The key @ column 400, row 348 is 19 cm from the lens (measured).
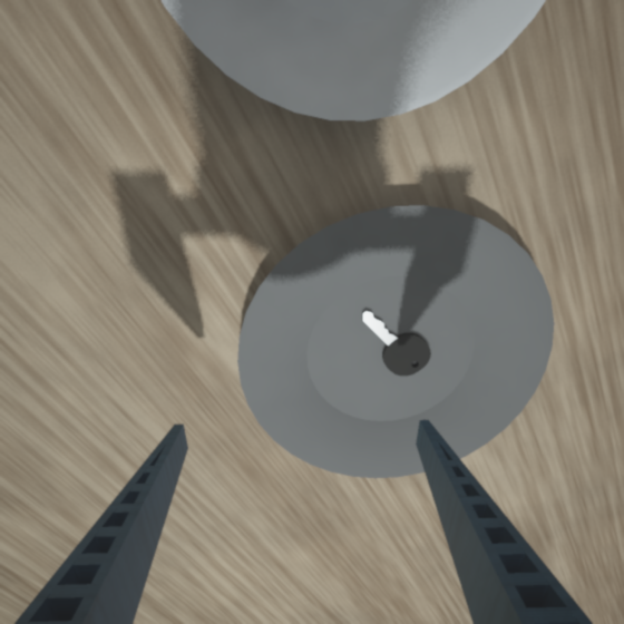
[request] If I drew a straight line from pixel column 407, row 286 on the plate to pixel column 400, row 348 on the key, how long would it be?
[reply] I get 3.3 cm.
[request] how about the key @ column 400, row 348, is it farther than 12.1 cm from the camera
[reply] Yes.
